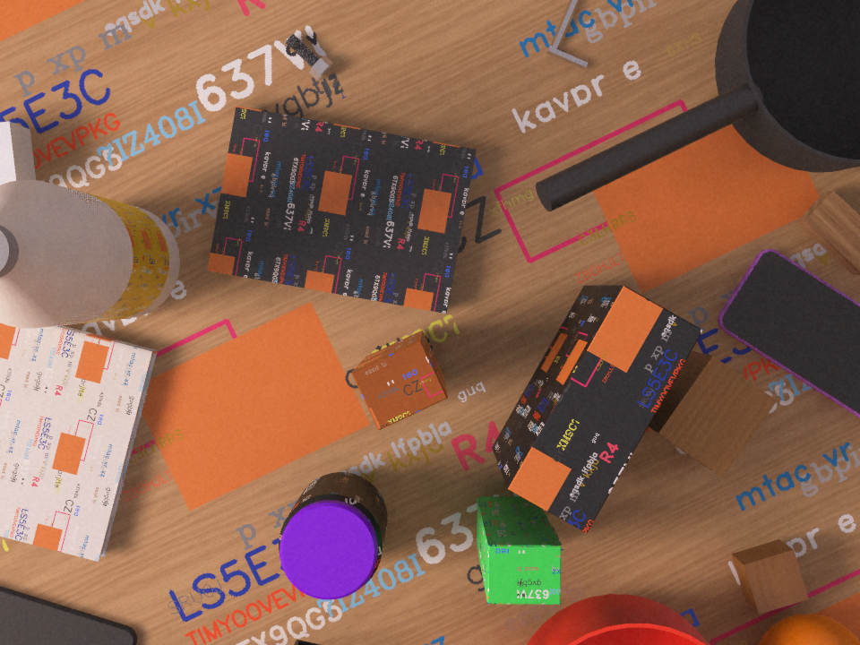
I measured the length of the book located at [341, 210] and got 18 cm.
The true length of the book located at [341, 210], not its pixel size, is 18 cm.
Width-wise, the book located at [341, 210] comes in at 12 cm.
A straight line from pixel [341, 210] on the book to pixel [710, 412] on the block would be 30 cm long.
